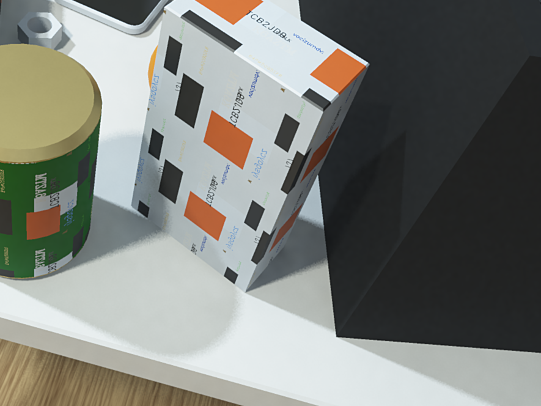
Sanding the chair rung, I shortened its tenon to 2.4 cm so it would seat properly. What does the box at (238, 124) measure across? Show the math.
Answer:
Distance from the camera: about 37.6 cm
Endpoints: (150, 92), (318, 171)
Apparent size = sqrt((318 - 150)^2 + (171 - 92)^2) = 186 px
Focal length: about 750 px
Physical size = distance from the camera * apparent size / focal length = 37.6 * 186 / 750 = 9.3 cm
